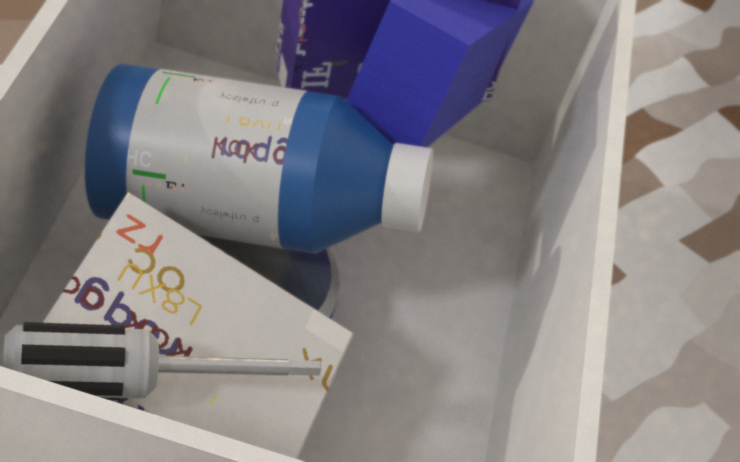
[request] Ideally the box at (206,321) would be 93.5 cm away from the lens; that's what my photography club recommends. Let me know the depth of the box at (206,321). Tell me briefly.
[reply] It's roughly 42.2 cm from the lens.
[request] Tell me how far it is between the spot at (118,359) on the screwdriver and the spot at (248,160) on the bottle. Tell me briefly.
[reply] About 9.4 cm apart.
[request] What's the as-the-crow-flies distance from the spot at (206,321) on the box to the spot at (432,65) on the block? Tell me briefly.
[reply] About 12.2 cm apart.
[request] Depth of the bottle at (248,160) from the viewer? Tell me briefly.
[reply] Its depth is about 44.1 cm.
